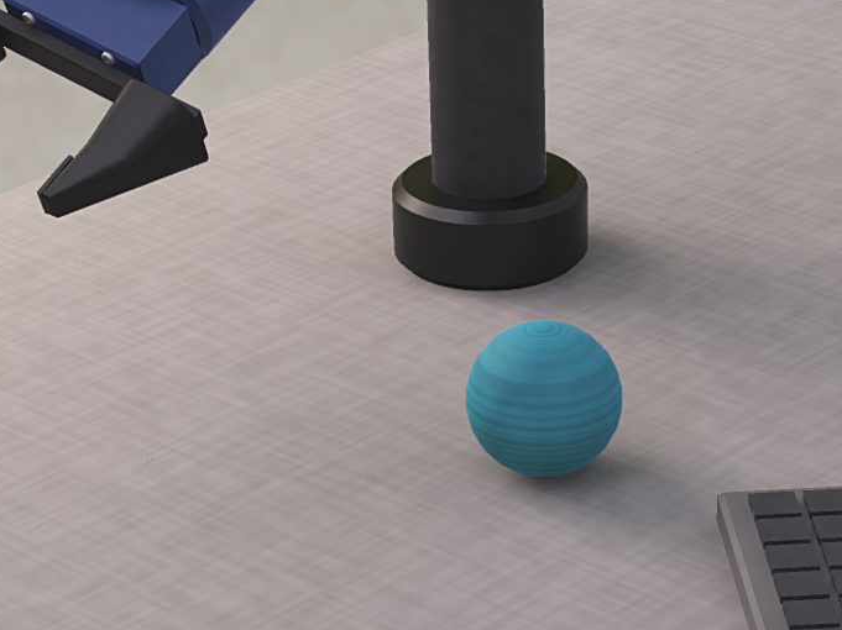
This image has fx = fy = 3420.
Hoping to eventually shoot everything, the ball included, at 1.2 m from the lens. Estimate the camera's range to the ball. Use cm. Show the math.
Real span ≈ 5.5 cm
Endpoints: (465, 398), (621, 398)
Span in pixels = 621 − 465 = 156 px
Depth = focal length × real span / span in pixels = 3420 × 5.5 / 156 = 120.6 cm
